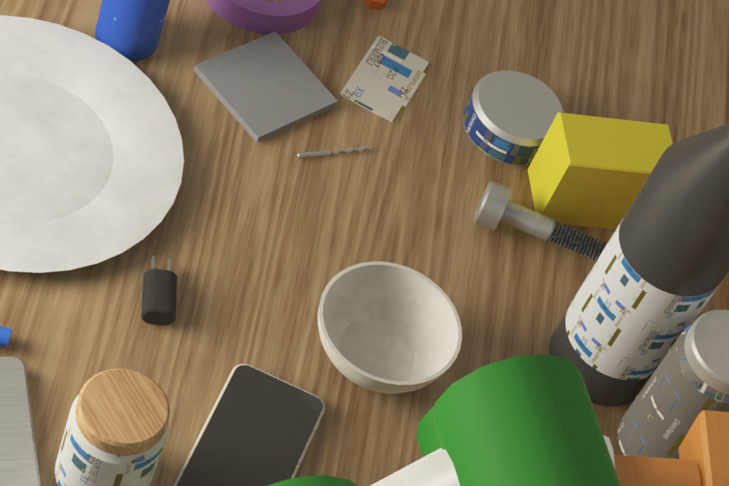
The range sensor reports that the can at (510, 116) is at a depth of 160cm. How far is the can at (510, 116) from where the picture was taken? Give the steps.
Distance from the camera = 160.0 cm, as given
Answer: 160.0 cm
